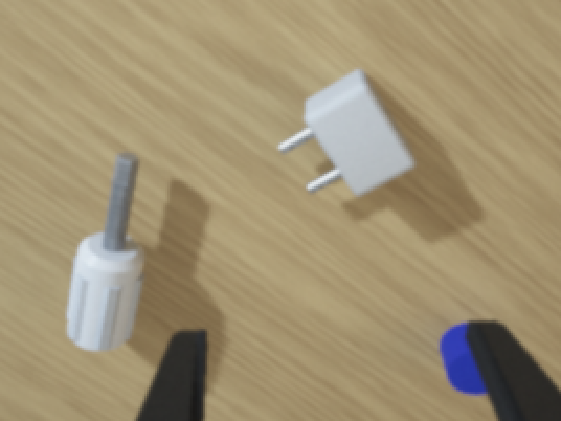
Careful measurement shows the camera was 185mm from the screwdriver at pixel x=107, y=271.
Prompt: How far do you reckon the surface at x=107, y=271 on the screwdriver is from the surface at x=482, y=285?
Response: Straight line: 118mm.

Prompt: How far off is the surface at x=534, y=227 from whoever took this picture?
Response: The depth is 195mm.

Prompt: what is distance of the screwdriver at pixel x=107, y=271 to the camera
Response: 185mm.

